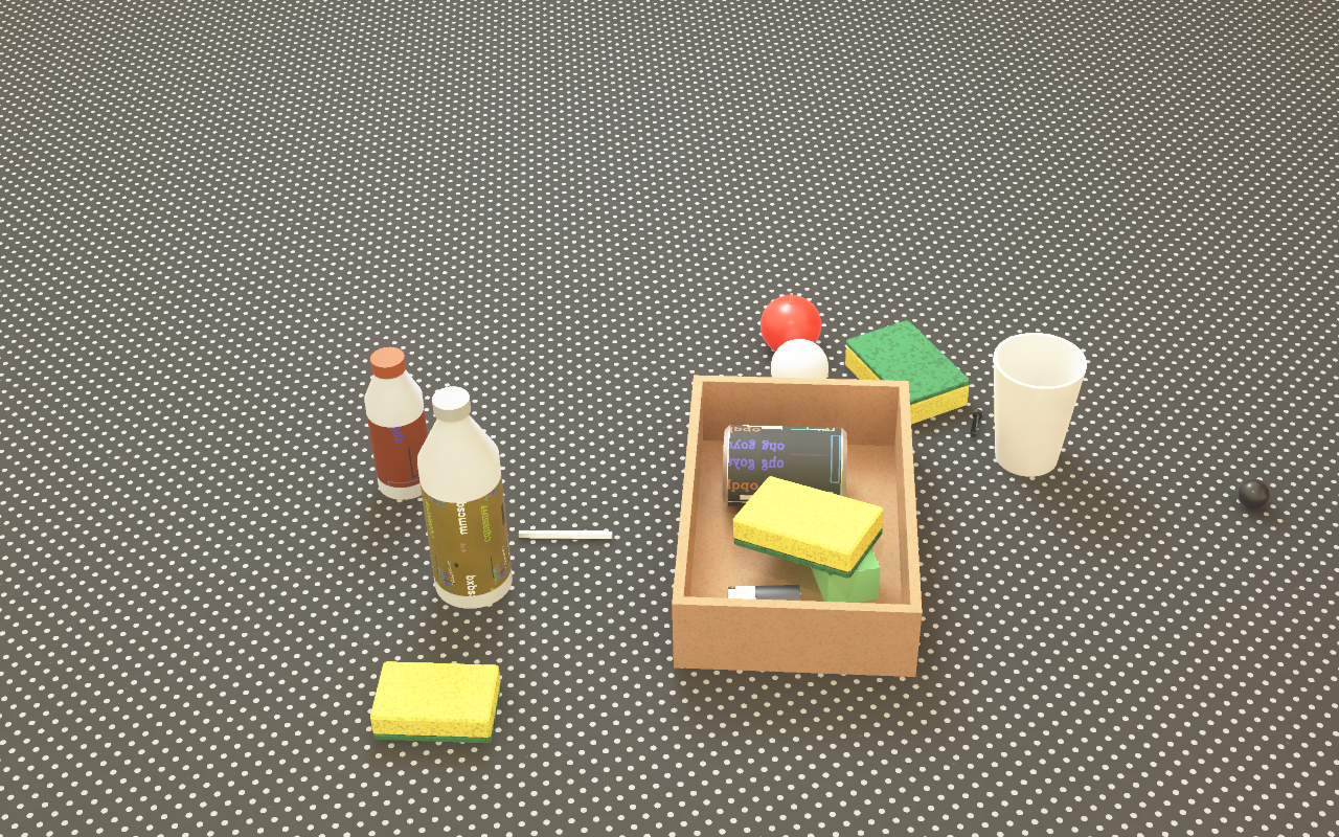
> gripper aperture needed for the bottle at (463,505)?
about 0.07 metres
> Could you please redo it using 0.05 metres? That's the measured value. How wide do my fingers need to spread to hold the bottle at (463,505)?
0.05 metres
